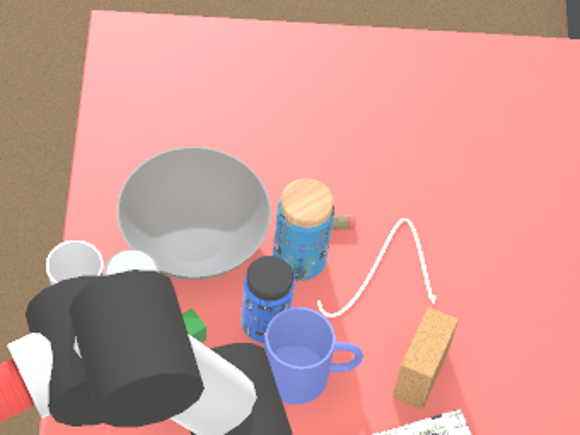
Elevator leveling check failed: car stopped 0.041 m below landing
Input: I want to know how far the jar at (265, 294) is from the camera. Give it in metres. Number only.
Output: 1.88
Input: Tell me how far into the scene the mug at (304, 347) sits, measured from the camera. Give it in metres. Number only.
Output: 1.98
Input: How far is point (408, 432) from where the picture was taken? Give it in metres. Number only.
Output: 1.89
